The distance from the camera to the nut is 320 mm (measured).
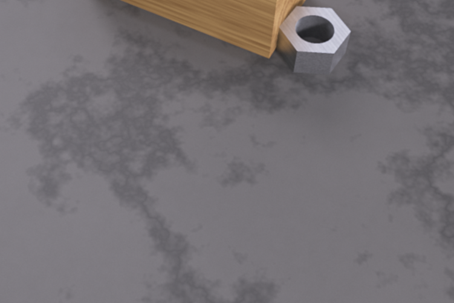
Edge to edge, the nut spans 29 mm.
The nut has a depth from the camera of 320 mm.
